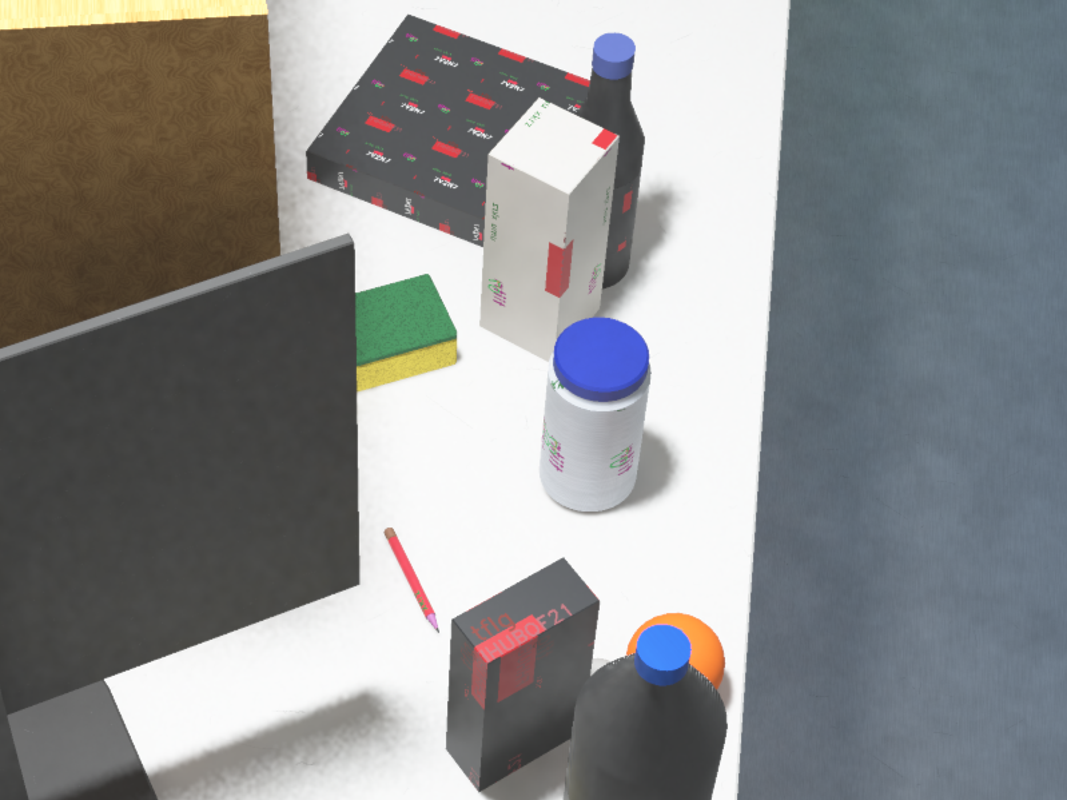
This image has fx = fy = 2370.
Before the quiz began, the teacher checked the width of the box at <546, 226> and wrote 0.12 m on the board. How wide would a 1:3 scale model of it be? 0.04 m.
